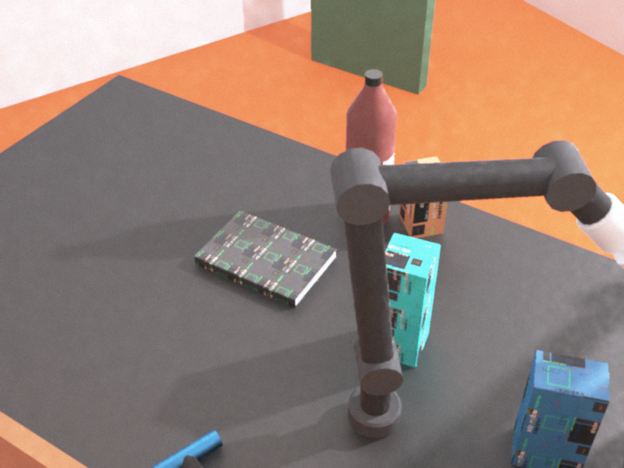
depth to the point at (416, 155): 3.21 meters
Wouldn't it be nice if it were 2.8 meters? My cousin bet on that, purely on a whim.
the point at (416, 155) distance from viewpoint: 3.21 meters
